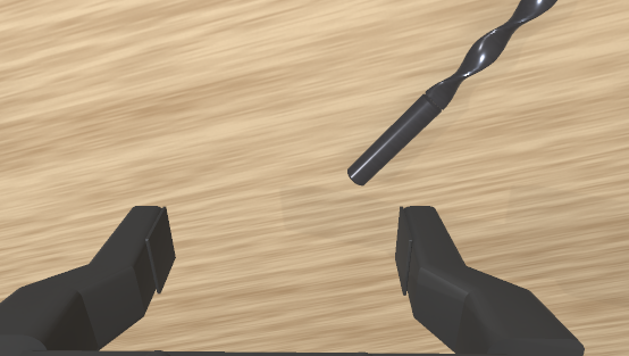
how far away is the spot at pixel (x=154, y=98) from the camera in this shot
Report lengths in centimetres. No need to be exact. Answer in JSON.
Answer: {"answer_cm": 14}
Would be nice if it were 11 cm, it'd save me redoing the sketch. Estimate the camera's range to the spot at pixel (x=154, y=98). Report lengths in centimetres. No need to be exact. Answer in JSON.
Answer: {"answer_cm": 14}
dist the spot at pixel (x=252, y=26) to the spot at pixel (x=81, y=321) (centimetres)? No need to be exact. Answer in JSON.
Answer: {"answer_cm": 8}
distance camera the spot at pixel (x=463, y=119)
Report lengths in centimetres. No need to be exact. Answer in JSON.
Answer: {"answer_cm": 14}
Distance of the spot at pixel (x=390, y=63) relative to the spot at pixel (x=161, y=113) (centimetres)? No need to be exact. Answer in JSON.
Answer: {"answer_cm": 7}
